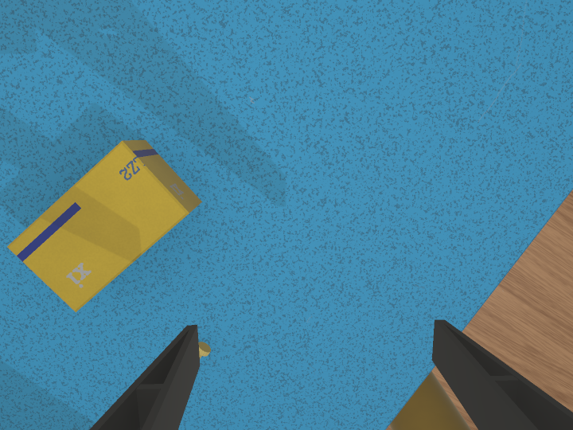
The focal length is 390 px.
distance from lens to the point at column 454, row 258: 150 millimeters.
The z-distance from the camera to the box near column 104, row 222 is 120 millimeters.
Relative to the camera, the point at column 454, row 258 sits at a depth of 150 millimeters.
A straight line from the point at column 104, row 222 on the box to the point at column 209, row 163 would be 40 millimeters long.
